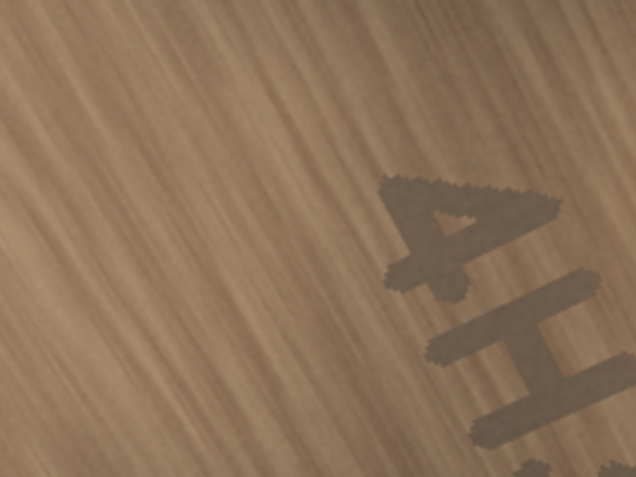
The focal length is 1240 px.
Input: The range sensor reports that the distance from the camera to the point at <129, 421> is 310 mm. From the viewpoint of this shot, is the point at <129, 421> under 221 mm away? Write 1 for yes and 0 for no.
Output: 0
